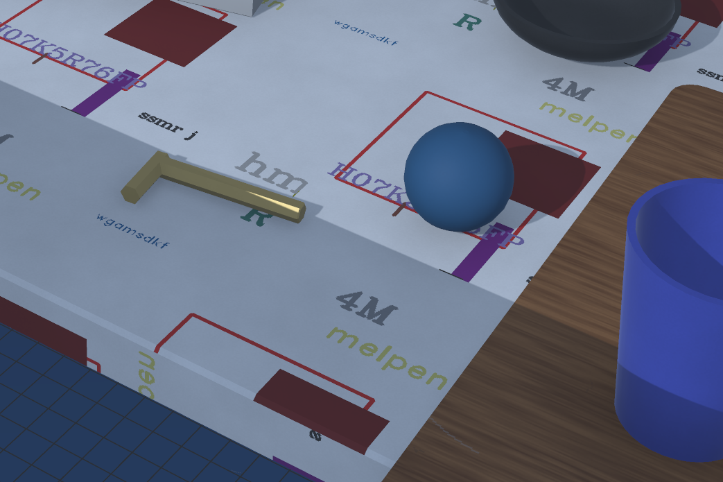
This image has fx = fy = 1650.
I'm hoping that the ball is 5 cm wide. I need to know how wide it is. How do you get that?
Distance: about 67.6 cm
Edges: (420, 215), (497, 138)
Apparent span = sqrt((497 - 420)^2 + (215 - 138)^2) = 109 px
True span = distance * apparent span / focal length = 67.6 * 109 / 1650 = 4.5 cm
